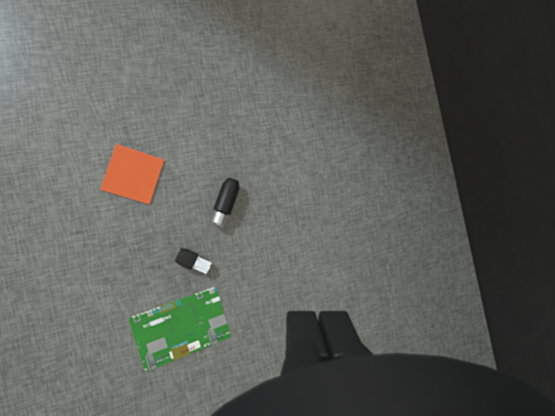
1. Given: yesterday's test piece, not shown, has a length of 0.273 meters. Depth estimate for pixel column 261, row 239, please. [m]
I'd say 0.341 meters.
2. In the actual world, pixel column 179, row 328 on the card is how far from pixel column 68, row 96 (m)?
Looks like 0.241 meters.
